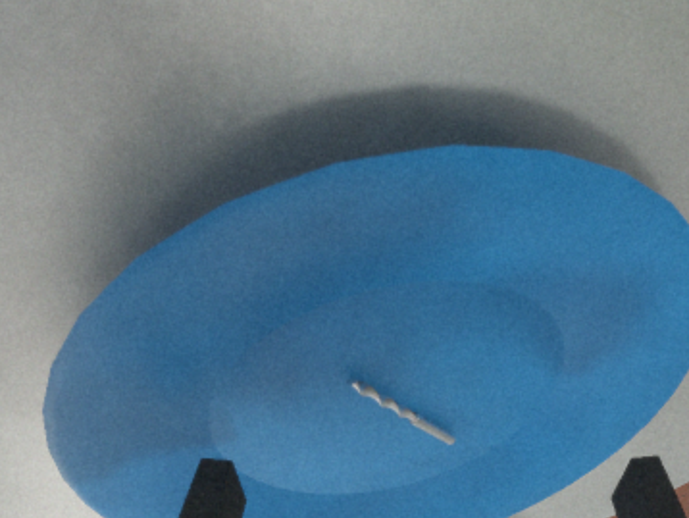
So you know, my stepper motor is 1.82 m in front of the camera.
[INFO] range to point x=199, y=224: 0.07 m
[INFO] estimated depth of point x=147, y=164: 0.08 m
